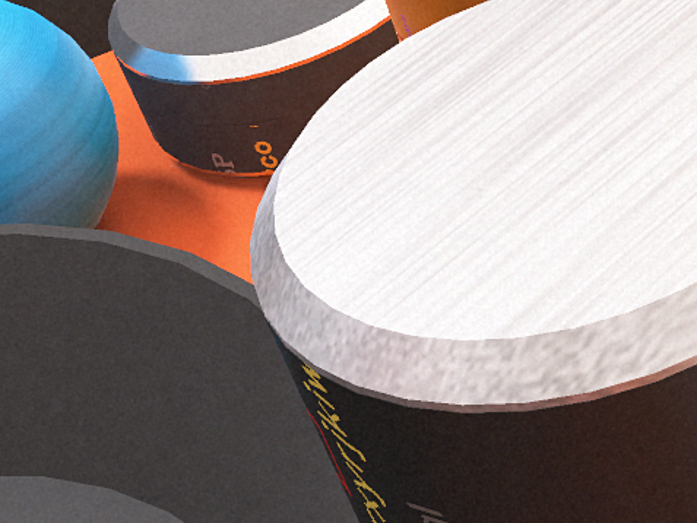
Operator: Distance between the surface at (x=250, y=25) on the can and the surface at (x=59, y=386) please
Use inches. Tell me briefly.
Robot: About 3.8 in.
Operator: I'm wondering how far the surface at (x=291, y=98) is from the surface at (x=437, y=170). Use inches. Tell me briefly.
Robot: Roughly 8.4 in in a straight line.
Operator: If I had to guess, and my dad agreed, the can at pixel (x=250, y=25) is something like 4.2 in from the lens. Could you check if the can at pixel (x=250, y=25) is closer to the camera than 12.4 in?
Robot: no
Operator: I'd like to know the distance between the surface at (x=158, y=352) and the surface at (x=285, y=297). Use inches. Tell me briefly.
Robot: That's roughly 6 in.
